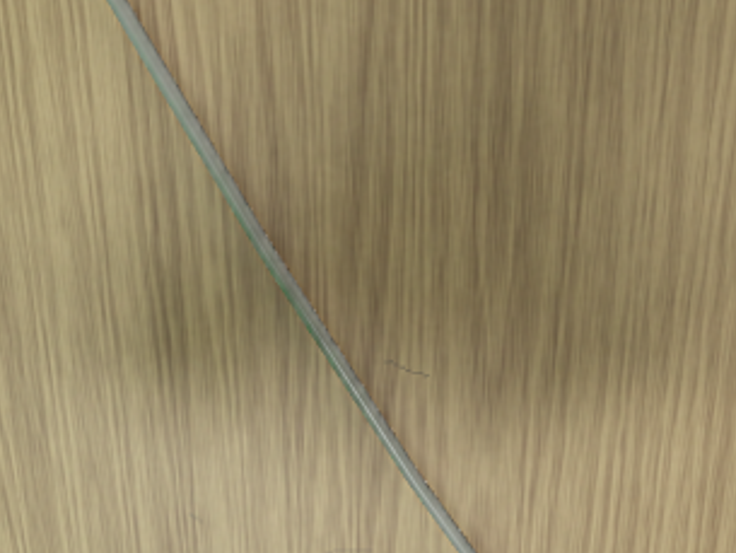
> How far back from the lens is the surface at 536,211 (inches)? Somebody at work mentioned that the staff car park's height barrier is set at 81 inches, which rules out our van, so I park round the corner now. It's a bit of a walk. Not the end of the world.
About 6.4 inches
